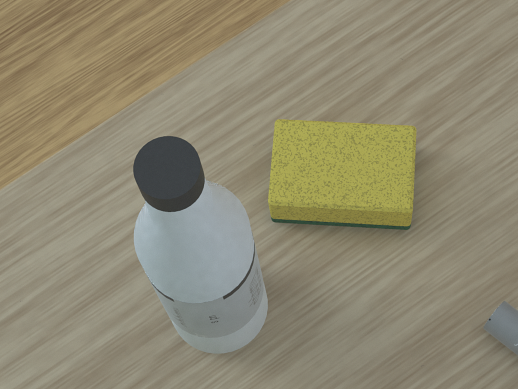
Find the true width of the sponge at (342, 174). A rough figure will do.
That'd be about 3 inches.

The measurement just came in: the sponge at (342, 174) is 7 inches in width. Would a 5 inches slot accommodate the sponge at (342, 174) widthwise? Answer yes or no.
no

